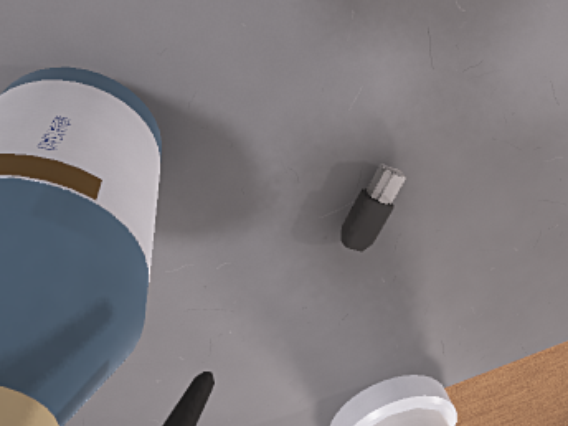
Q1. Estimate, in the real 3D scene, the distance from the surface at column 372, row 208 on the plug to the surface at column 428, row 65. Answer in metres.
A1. Roughly 0.067 m.

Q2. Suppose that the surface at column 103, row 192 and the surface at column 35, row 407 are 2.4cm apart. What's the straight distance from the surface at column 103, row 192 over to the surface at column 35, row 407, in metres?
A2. I get 0.024 m.

